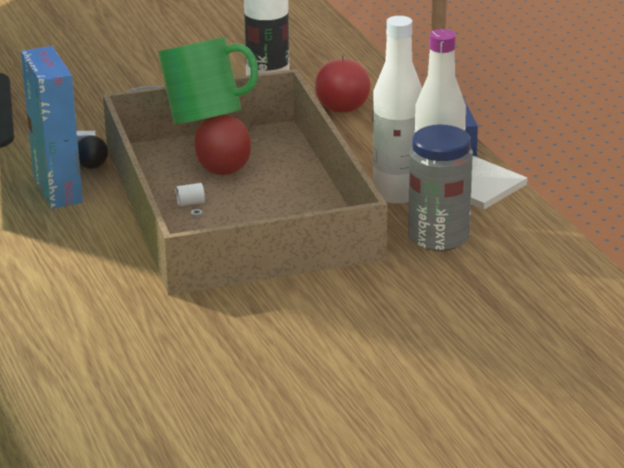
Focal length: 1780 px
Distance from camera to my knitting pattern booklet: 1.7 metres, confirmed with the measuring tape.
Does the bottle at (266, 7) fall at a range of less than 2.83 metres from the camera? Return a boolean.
True
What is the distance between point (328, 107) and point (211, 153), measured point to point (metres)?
0.25 metres.
